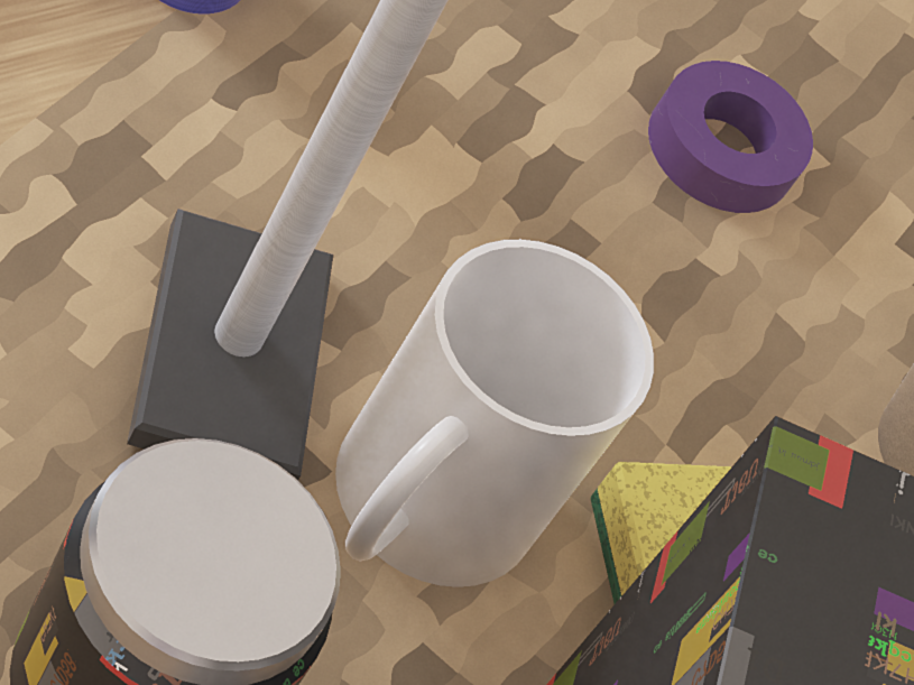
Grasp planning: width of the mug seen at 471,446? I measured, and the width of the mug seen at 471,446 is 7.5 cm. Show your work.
Physical size ≈ 7.5 cm (as stated)
There's nothing to calculate: the width is 7.5 cm.
